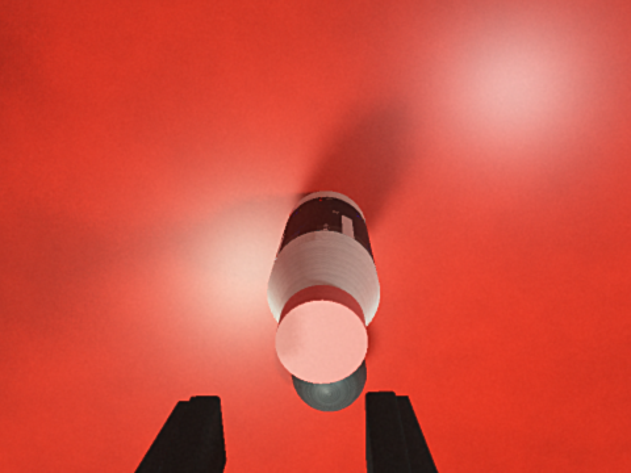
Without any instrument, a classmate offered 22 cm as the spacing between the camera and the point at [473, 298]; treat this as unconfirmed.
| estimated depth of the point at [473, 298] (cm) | 30 |
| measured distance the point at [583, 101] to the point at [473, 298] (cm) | 12 |
